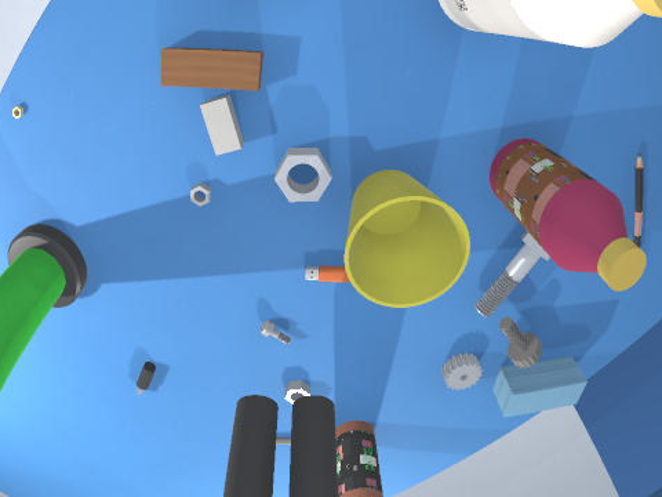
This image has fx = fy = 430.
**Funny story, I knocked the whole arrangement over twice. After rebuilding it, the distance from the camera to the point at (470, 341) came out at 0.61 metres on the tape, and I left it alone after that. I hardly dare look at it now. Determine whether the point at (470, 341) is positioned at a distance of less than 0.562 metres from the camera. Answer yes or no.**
no

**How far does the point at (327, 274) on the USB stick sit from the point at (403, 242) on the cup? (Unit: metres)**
0.101 metres

